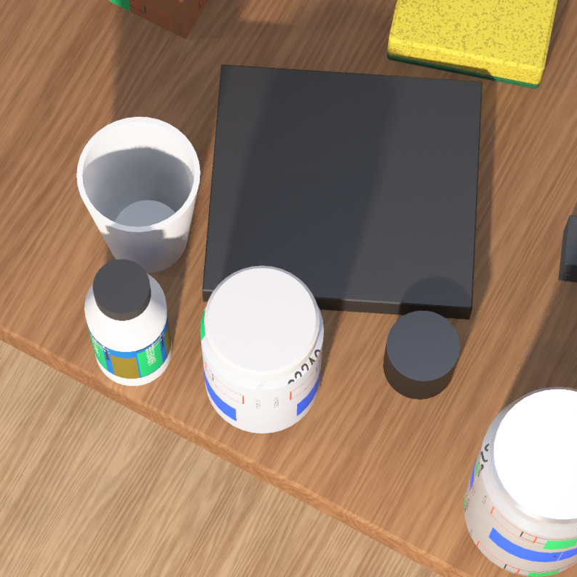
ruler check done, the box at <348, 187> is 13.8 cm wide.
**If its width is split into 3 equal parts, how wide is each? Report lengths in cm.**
4.6 cm

